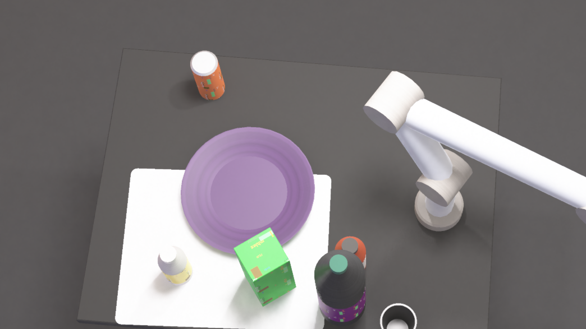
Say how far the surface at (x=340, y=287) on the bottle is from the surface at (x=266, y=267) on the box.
0.15 meters

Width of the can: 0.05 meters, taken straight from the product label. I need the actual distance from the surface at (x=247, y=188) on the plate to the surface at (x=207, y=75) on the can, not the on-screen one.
0.23 meters

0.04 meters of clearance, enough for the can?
no

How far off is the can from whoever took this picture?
2.26 meters

